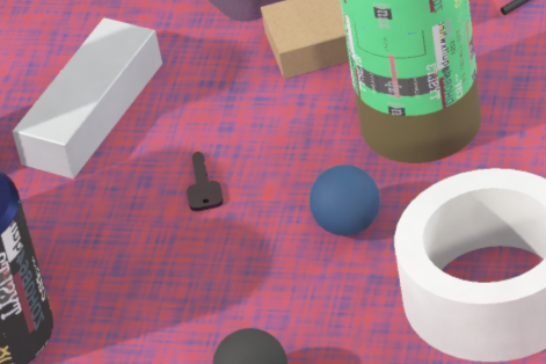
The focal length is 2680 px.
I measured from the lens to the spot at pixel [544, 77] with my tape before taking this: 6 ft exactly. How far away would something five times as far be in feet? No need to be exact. 30 ft
